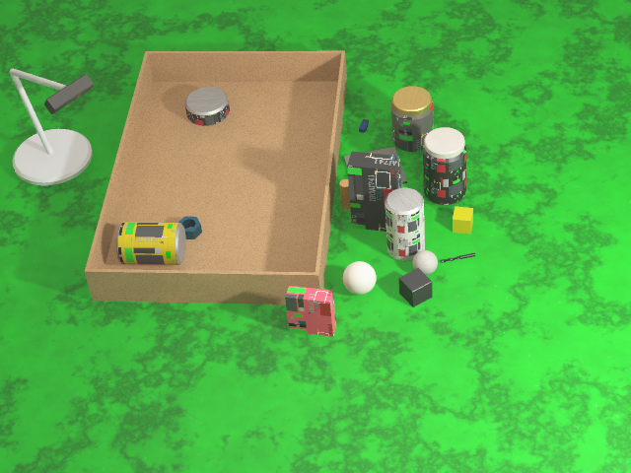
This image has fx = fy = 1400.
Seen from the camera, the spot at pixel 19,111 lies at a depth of 9.2 feet.
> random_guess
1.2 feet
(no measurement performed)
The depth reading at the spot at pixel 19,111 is 9.2 feet.
